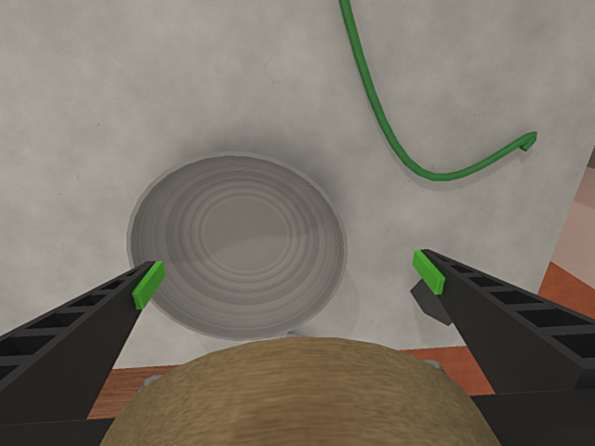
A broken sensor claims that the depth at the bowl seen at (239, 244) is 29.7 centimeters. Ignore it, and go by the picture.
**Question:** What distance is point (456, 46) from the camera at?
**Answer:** Roughly 21.9 centimeters.

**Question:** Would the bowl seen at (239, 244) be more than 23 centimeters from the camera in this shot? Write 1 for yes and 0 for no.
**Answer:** 1

